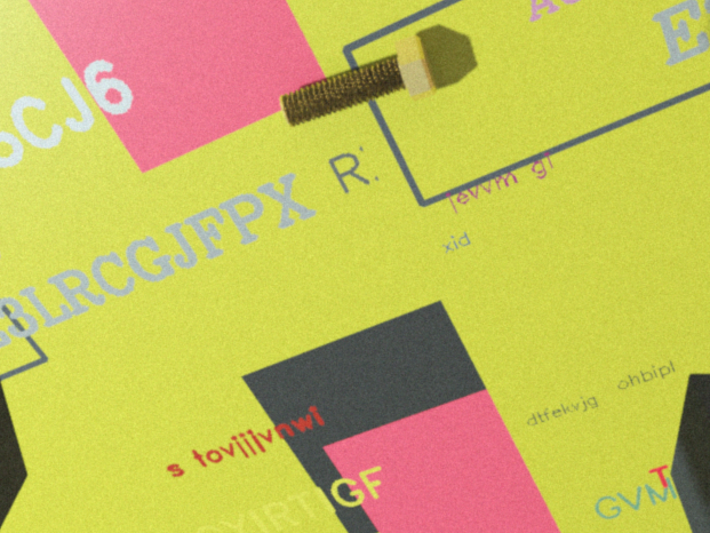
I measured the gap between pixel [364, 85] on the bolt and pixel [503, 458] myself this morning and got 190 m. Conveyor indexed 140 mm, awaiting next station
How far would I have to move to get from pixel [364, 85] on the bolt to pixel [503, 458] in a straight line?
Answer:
190 m can't be right. It looks like about 187 mm.
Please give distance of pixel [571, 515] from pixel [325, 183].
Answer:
roughly 201 mm
